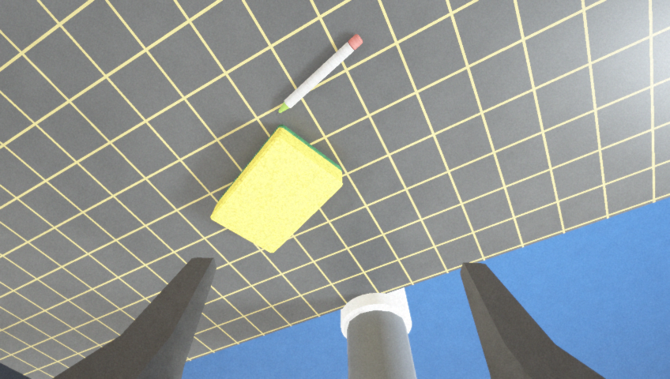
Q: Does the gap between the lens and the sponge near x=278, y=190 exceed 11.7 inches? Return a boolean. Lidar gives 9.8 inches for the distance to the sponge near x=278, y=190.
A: false
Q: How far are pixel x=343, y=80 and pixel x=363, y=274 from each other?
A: 7.4 inches
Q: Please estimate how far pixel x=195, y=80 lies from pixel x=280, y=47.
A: 2.4 inches
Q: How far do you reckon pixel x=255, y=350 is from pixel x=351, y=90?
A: 60.8 inches
